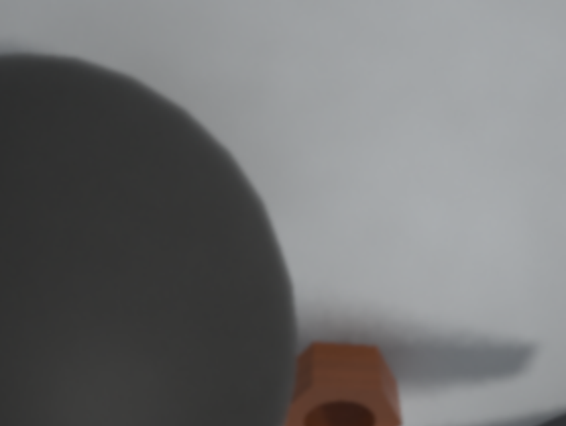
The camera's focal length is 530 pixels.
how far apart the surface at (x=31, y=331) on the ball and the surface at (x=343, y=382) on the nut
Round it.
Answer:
That's roughly 6 cm.
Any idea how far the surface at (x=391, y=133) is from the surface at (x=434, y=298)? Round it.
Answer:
Looks like 3 cm.
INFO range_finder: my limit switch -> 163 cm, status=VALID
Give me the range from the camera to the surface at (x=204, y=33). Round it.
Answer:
The camera is 6 cm from the surface at (x=204, y=33).
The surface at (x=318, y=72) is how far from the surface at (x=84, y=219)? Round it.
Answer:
The distance is about 4 cm.
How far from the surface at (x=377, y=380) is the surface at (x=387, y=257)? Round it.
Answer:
roughly 2 cm
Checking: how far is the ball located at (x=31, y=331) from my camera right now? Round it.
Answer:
It's about 3 cm away.
